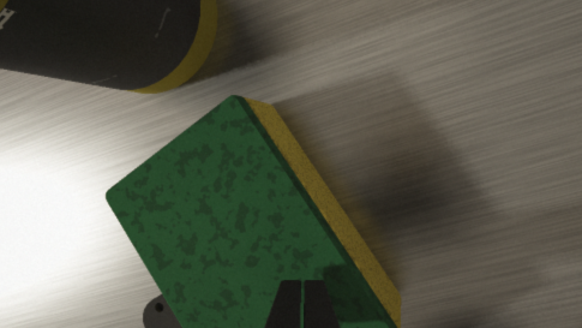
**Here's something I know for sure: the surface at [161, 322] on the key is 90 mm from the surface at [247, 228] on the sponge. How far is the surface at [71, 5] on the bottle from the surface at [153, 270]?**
97 mm

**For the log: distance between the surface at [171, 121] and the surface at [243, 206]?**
77 mm

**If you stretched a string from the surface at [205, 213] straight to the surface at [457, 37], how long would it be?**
125 mm

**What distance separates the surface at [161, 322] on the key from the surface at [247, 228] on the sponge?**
90 mm

